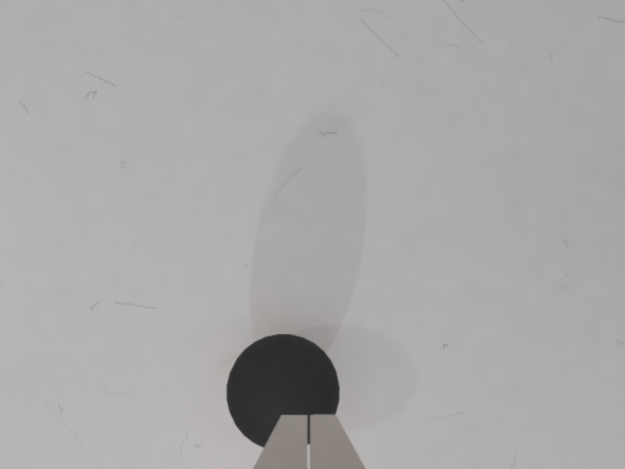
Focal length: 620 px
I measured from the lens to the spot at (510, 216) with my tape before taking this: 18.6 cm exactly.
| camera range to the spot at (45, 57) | 18.1 cm |
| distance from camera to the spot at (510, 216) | 18.6 cm |
